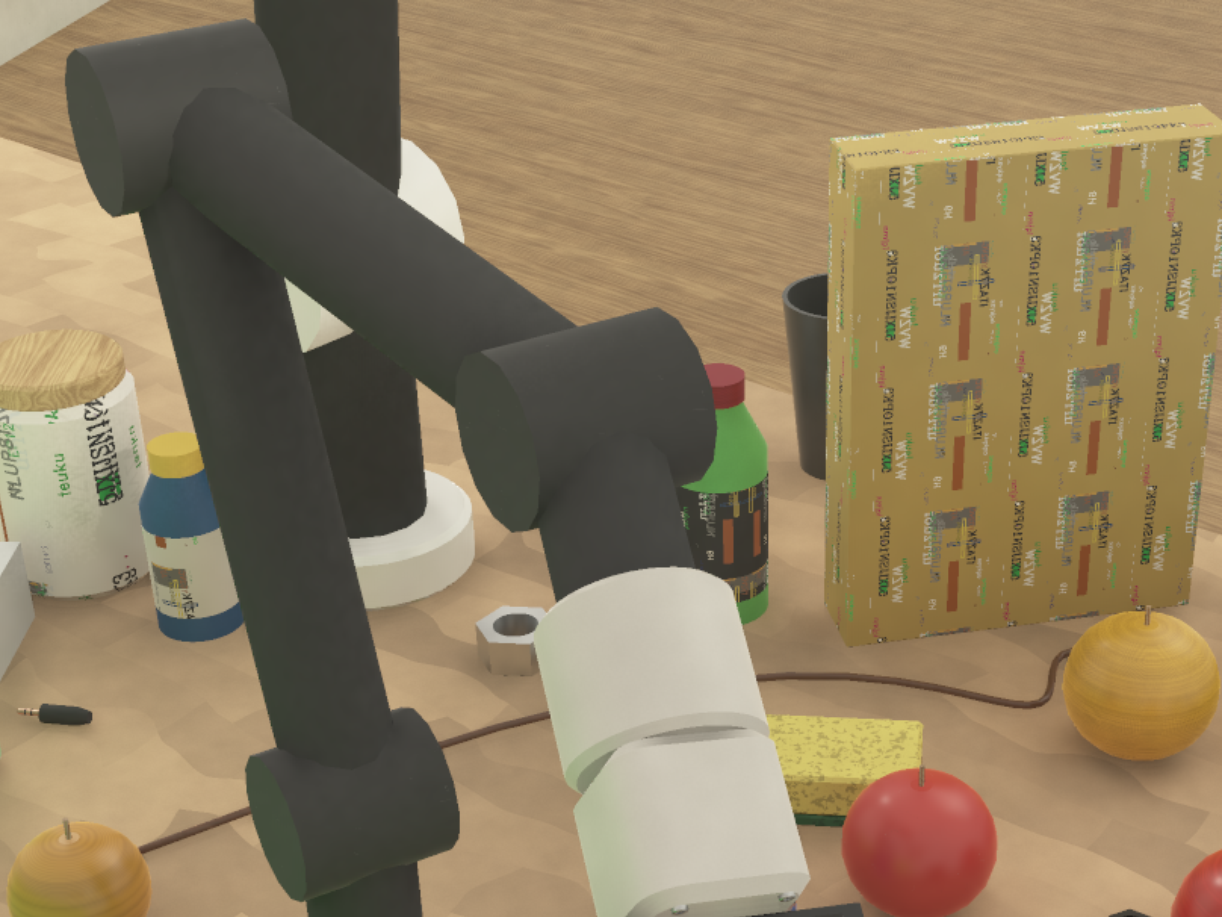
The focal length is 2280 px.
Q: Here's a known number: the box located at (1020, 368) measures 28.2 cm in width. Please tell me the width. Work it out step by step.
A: True size = 28.2 cm (your figure)
There's nothing to calculate: the width is 28.2 cm.
